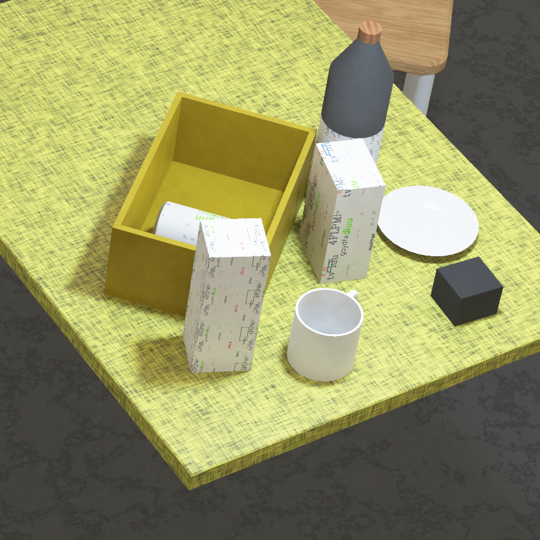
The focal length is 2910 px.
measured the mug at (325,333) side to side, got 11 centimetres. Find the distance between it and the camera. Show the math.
Real size ≈ 11.0 cm (your figure)
Edge pixels: (291, 327), (358, 339)
Size in the image = √((358 - 291)² + (339 - 327)²) = 68 px
Distance = focal length · real size / size in the image = 2910 · 11.0 / 68 = 470.7 cm
